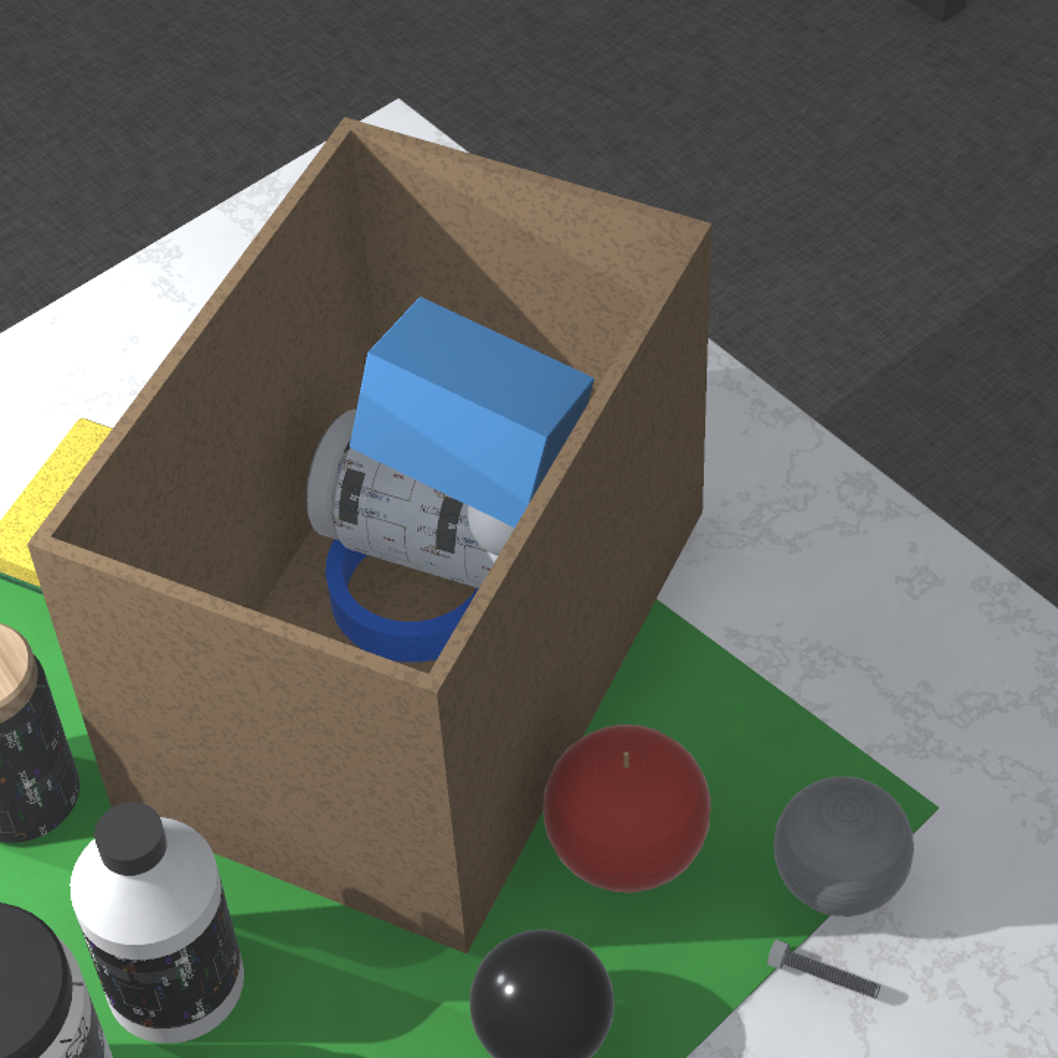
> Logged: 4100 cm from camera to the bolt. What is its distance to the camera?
That 4100 cm doesn't fit this picture. I'd estimate 114.6 cm.
